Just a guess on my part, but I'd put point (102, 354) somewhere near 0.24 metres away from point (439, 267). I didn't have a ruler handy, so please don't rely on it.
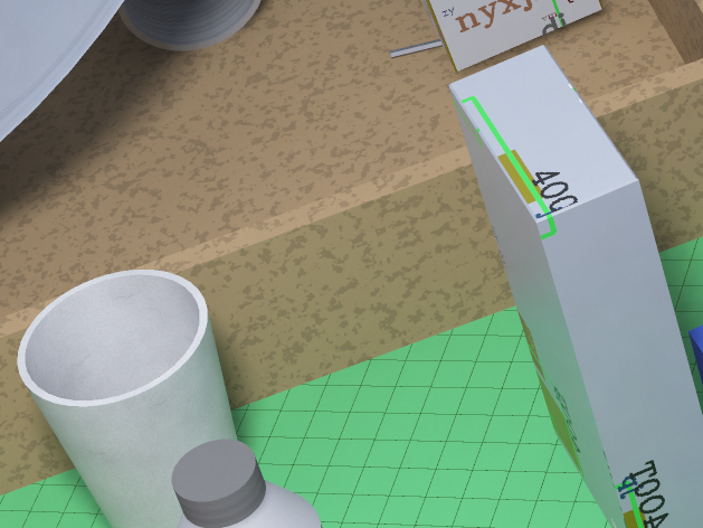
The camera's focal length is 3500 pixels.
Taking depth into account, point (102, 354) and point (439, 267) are 0.14 metres apart.
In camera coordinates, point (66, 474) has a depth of 1.4 metres.
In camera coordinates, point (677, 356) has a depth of 1.22 metres.
